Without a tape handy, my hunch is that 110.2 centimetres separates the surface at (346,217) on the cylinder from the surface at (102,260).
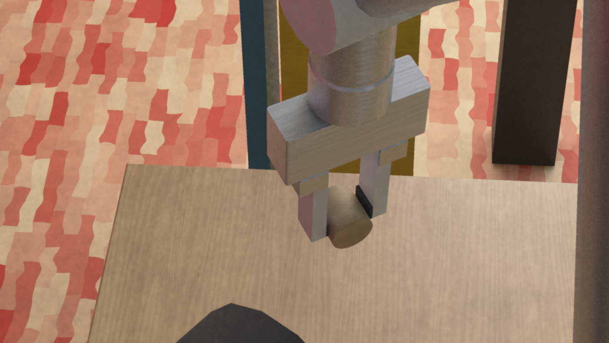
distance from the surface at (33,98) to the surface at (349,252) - 155.8 centimetres
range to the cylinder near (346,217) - 110.9 centimetres
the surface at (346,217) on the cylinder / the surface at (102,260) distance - 144.9 centimetres
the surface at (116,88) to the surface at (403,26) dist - 114.7 centimetres
